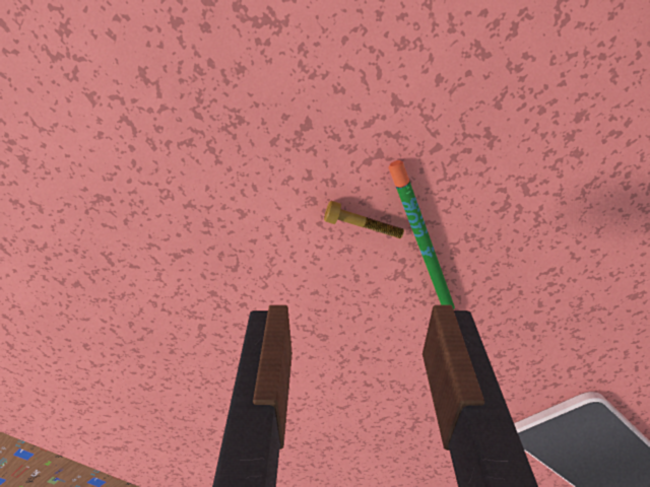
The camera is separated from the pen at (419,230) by 20.5 cm.
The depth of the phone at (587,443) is 31.2 cm.
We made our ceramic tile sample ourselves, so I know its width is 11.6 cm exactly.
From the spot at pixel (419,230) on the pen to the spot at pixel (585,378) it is 18.6 cm.
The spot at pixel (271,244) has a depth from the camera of 22.1 cm.
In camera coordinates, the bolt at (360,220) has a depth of 20.2 cm.
